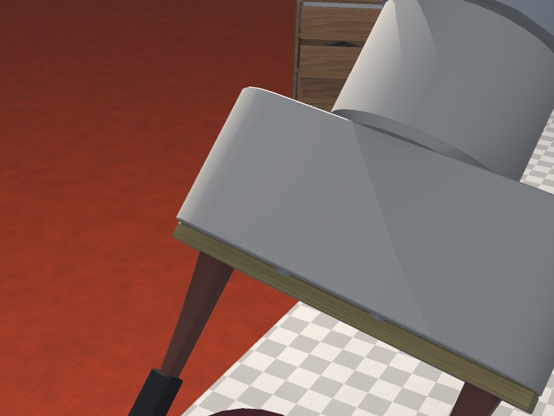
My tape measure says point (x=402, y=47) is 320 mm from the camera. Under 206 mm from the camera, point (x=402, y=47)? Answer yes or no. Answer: No
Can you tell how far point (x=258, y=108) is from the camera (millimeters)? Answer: The camera is 342 mm from point (x=258, y=108).
